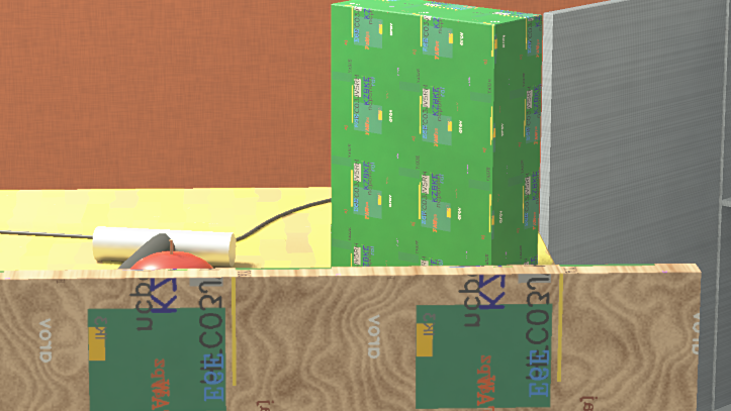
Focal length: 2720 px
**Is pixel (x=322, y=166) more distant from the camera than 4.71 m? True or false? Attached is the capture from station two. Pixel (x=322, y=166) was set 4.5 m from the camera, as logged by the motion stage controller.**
false

